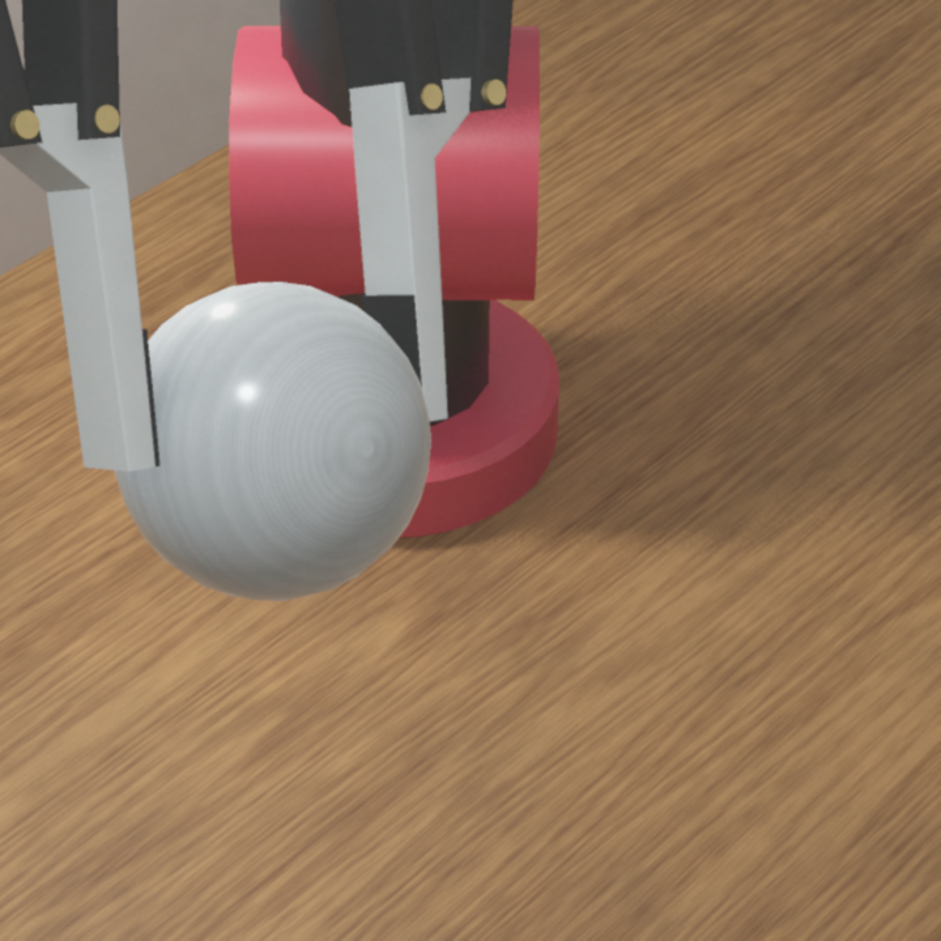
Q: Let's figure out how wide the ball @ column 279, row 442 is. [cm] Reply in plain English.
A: I'd say 4.9 centimetres.
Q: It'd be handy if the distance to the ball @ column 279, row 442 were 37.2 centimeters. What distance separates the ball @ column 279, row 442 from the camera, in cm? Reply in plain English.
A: Around 40.5 centimetres.
